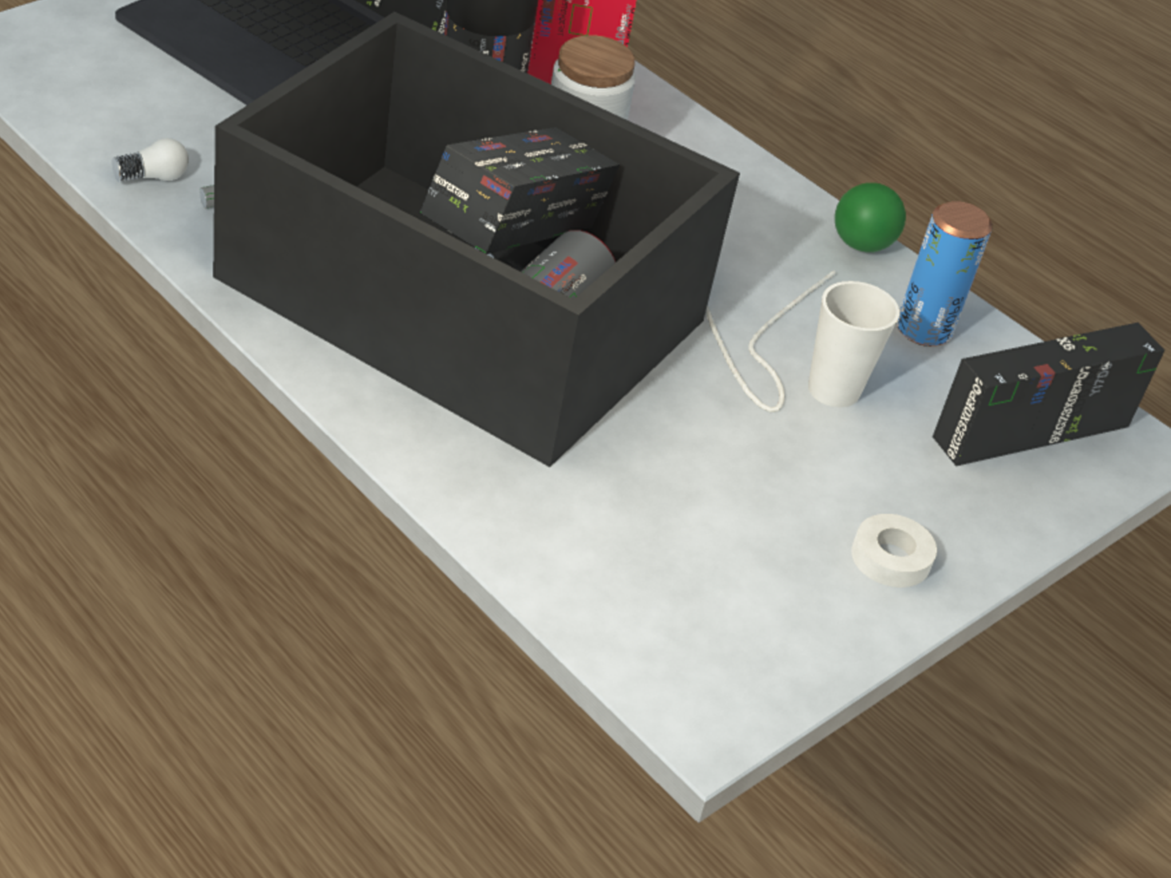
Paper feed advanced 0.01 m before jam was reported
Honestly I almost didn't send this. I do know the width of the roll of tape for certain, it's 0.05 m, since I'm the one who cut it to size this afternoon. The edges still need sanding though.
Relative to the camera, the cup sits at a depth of 1.27 m.
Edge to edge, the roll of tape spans 0.05 m.
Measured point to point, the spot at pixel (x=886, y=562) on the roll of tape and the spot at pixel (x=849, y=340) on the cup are 0.16 m apart.
